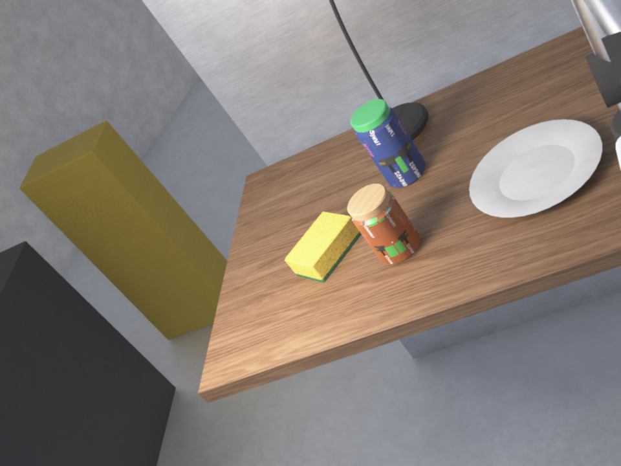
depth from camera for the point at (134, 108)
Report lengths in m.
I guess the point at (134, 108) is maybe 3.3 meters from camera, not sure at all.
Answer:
~4.13 meters
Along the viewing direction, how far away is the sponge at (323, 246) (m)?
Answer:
~1.39 meters
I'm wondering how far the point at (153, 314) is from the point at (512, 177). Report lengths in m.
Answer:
~1.77 meters
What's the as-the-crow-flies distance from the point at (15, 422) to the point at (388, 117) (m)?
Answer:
~1.27 meters
